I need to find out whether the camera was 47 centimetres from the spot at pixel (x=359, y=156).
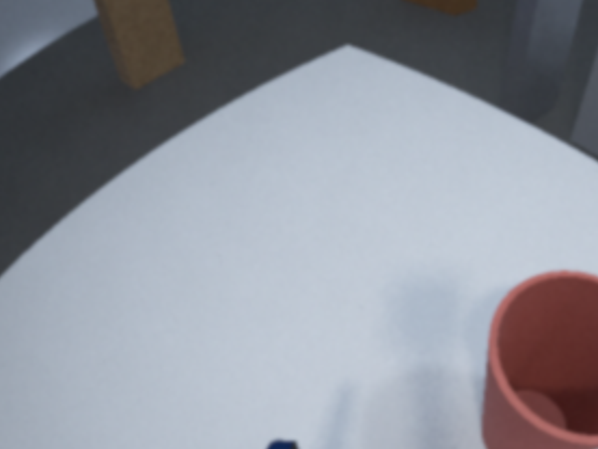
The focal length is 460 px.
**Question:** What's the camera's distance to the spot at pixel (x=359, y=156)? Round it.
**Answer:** 37 centimetres

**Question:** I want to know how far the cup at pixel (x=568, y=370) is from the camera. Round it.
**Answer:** 18 centimetres

